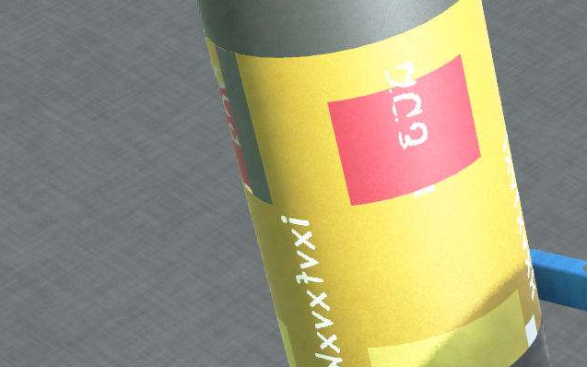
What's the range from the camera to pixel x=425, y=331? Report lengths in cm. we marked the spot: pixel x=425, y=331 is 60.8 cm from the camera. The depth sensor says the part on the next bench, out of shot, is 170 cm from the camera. 60.8 cm
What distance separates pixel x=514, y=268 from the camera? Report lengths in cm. 62 cm
